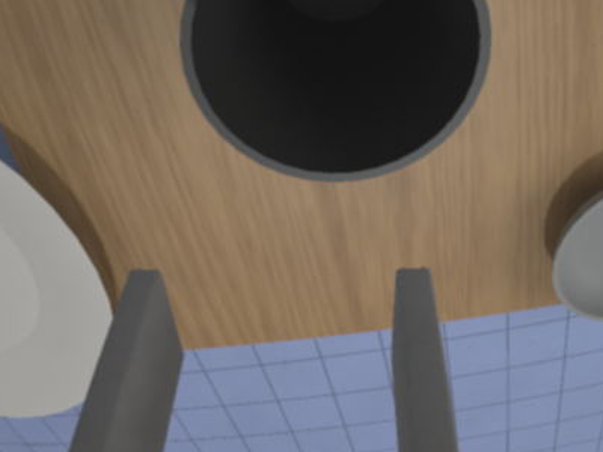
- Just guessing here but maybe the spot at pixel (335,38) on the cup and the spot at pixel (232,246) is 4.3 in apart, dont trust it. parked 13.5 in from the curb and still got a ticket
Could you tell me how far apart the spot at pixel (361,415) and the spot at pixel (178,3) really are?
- 11.7 in.
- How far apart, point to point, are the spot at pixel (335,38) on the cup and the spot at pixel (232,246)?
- 5.3 in.
